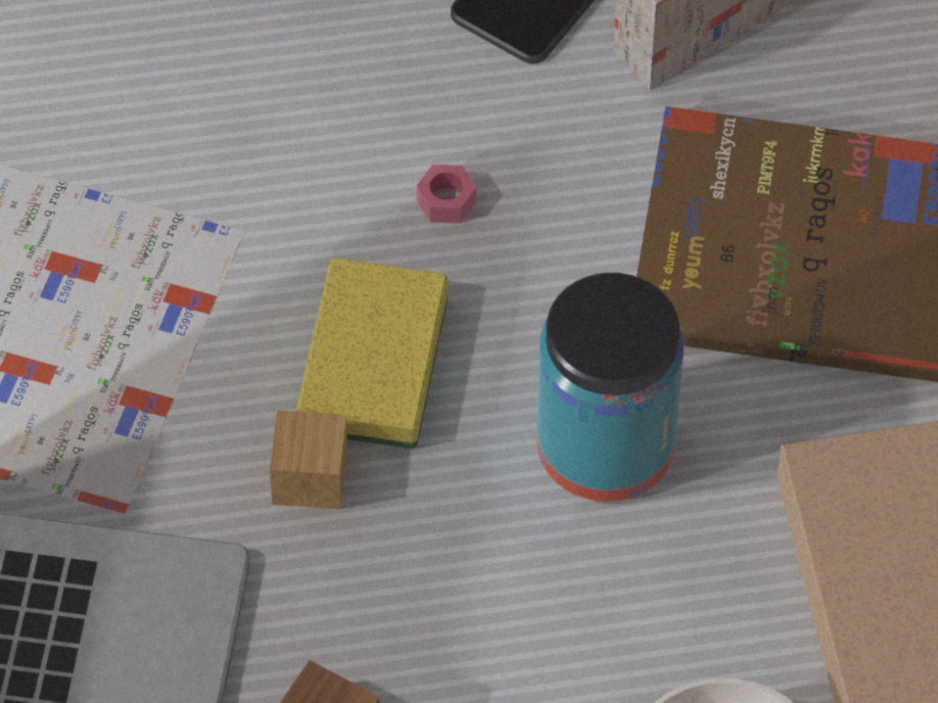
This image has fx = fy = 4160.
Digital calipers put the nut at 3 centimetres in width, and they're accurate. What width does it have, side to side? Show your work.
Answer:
Physical size = 3.0 cm (as stated)
There's nothing to calculate: the width is 3.0 cm.
